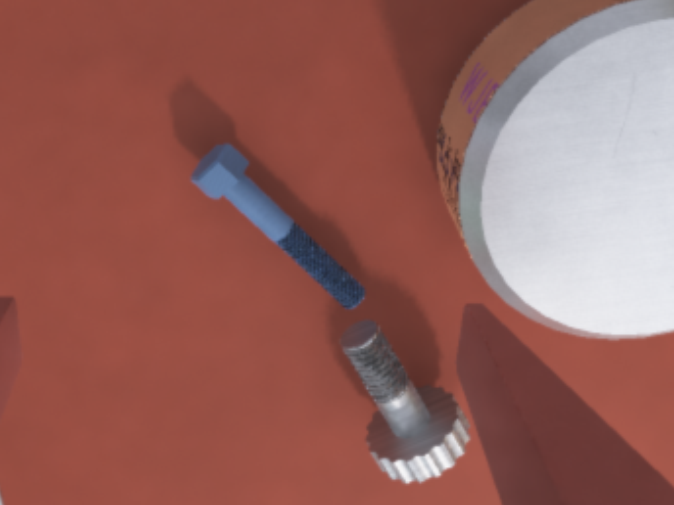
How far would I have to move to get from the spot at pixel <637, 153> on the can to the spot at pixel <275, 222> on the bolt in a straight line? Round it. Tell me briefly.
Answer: It's about 9 cm.
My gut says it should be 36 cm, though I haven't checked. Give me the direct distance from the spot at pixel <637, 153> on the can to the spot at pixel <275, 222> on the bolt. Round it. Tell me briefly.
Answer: Roughly 9 cm in a straight line.
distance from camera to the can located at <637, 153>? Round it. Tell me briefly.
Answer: Somewhere near 19 cm.
